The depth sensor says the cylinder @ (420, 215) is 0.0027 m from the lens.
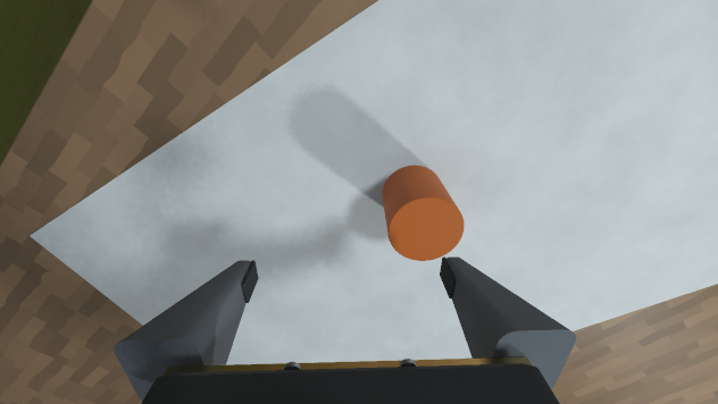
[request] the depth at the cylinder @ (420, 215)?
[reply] It looks closer to 0.189 m, so I'd double-check that 0.0027 m.
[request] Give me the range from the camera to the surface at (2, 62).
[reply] 0.948 m
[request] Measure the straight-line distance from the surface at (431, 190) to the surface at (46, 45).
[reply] 1.357 m
